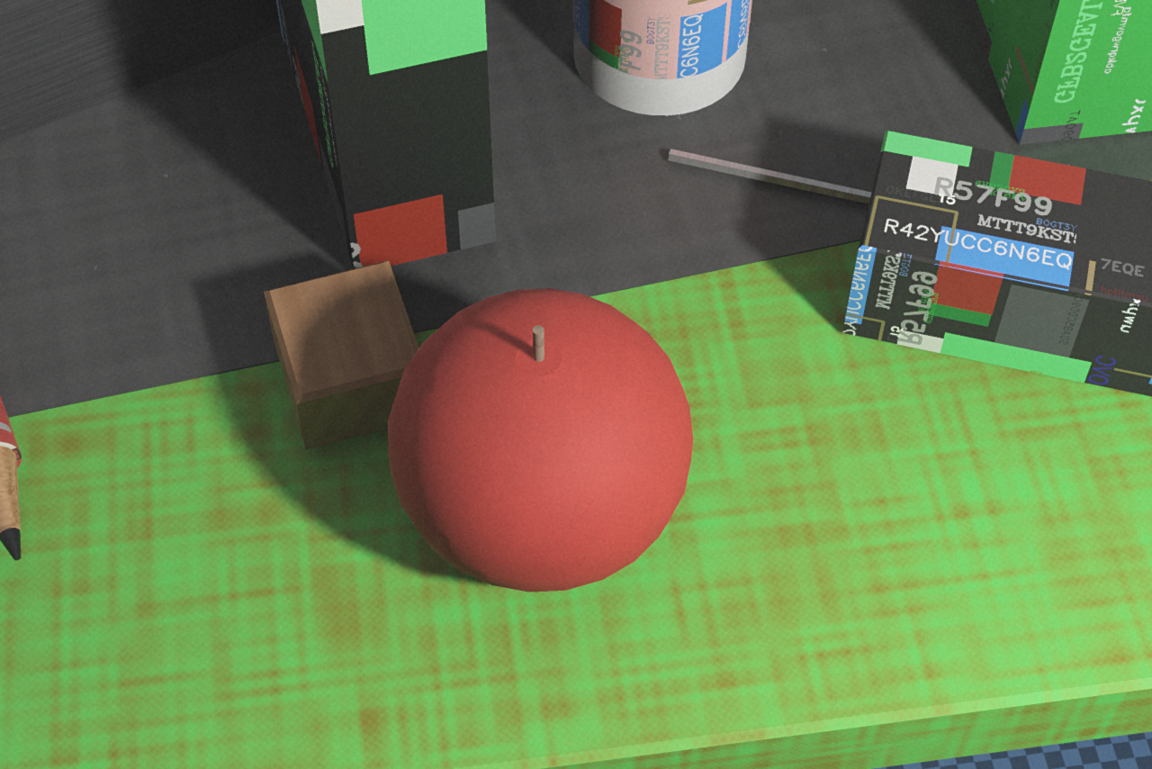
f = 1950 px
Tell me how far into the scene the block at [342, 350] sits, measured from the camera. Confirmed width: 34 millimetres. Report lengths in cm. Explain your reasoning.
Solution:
Actual size ≈ 3.4 cm (as stated)
Edges: (282, 371), (414, 336)
Apparent size = sqrt((414 - 282)^2 + (371 - 336)^2) = 137 px
Distance from the camera = focal length * actual size / apparent size = 1950 * 3.4 / 137 = 48.4 cm
